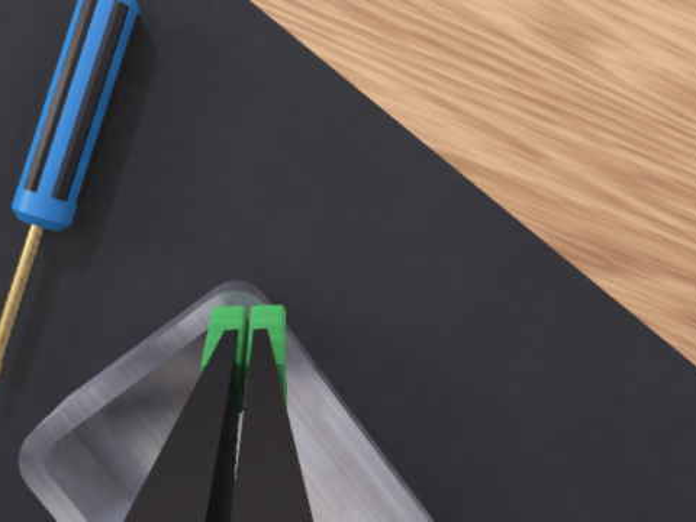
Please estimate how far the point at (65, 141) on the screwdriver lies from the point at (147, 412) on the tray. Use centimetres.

9.3 cm

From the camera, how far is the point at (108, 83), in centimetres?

20 cm

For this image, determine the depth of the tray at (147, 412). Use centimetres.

21.9 cm

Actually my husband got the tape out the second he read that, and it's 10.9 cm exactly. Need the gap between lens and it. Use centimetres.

10.9 cm

